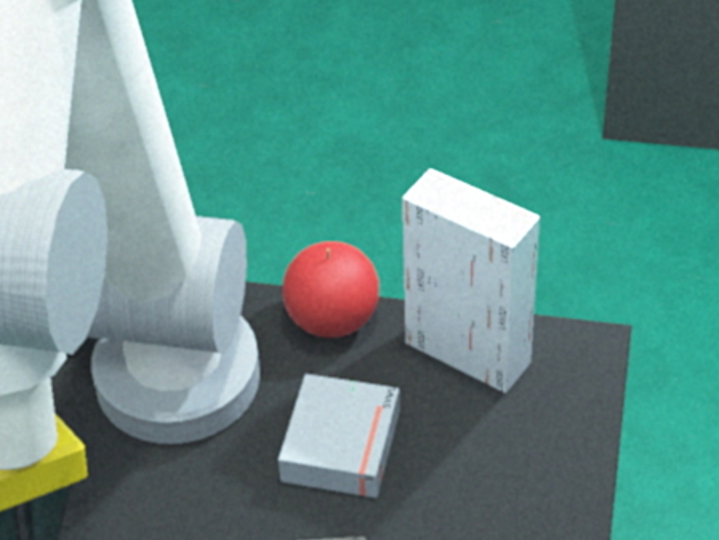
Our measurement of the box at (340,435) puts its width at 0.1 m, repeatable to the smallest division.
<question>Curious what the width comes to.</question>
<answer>0.1 m</answer>
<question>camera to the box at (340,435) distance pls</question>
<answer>~1.61 m</answer>
